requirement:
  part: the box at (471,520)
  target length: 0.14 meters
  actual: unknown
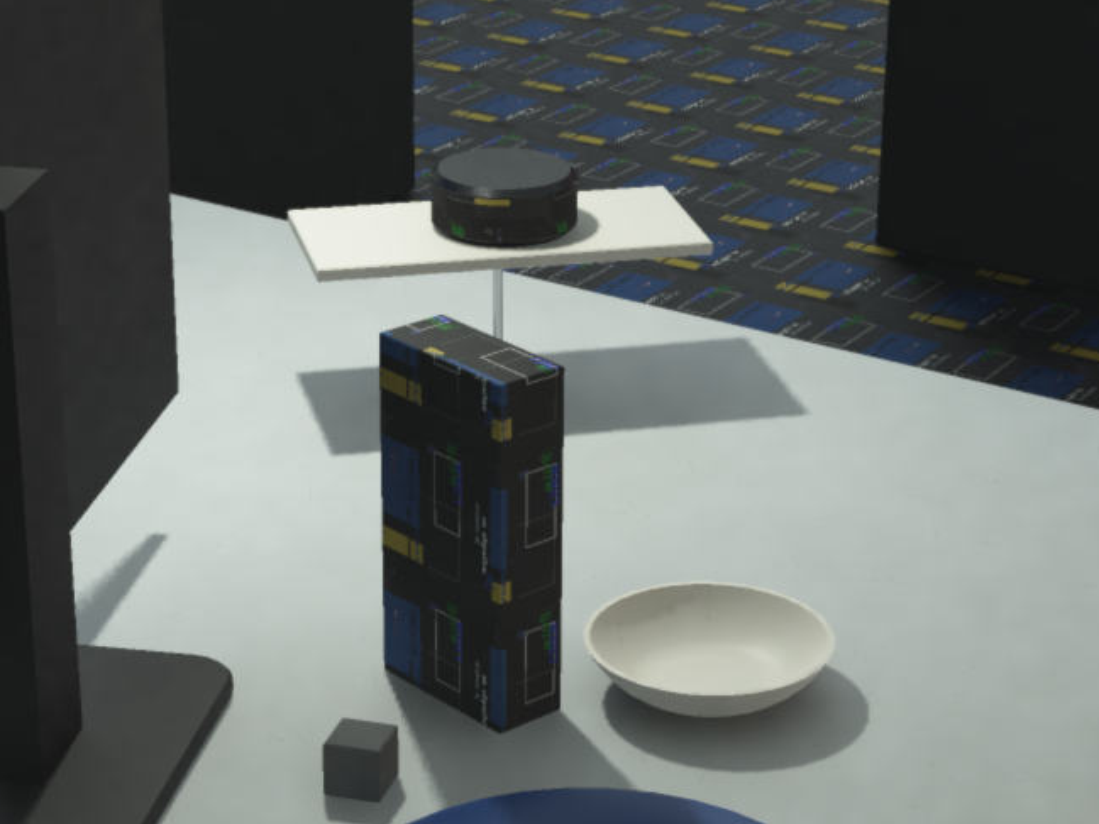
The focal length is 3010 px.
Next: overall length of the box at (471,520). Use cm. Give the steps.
Distance ≈ 140.8 cm
Endpoints: (471, 327), (471, 716)
Apparent span = 716 − 327 = 389 px
Physical span = distance × apparent span ÷ focal length = 140.8 × 389 ÷ 3010 = 18.2 cm
